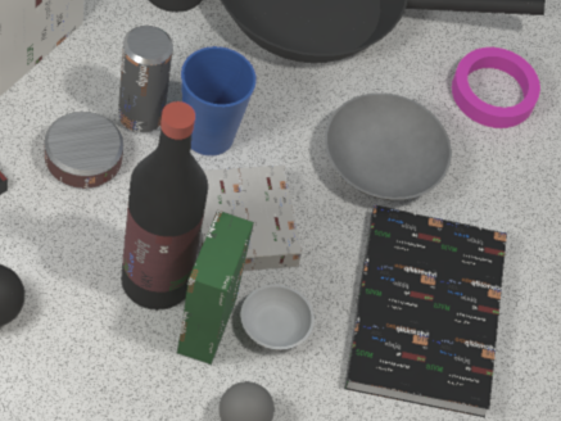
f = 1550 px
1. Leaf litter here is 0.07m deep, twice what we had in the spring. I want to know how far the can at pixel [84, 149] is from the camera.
1.71m.
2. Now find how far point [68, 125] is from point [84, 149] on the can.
0.04m.
